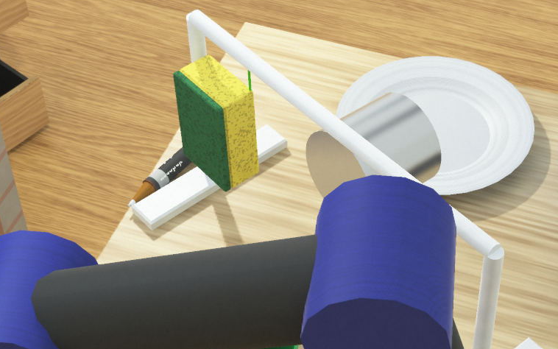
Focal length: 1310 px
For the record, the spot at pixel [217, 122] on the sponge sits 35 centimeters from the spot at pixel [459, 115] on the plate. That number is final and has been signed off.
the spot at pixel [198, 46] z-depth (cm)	126.6
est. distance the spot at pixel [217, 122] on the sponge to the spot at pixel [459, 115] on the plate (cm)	35
